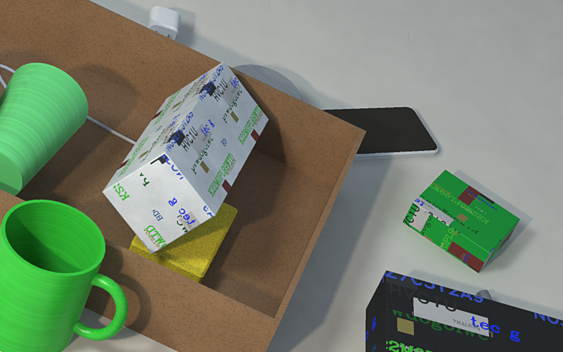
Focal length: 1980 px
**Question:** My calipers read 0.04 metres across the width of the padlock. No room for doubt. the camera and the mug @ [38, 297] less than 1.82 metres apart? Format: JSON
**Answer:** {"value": true}

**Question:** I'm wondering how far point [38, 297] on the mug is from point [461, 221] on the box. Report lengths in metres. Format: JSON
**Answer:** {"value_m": 0.49}

